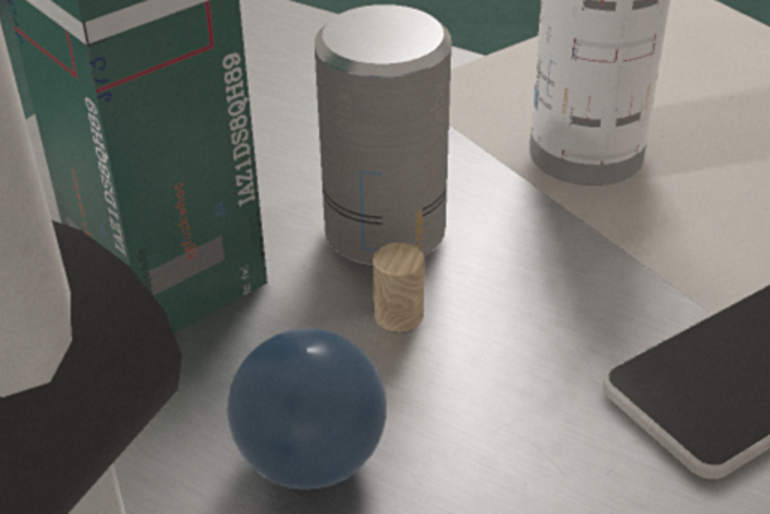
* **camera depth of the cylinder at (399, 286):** 54cm
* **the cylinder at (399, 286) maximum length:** 4.3cm
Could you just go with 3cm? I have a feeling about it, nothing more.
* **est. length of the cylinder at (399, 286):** 4.3cm
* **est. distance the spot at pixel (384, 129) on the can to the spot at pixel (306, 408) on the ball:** 15.6cm
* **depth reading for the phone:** 52.3cm
